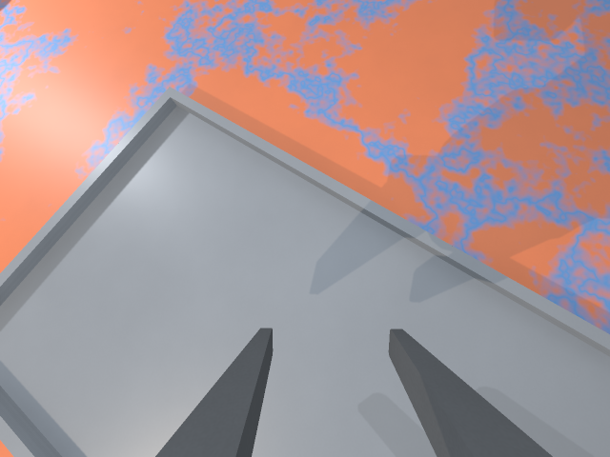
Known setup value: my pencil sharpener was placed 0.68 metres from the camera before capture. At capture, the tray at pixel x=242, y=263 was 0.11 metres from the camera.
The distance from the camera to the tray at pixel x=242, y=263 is 0.11 metres.
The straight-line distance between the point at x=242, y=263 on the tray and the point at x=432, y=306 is 0.09 metres.
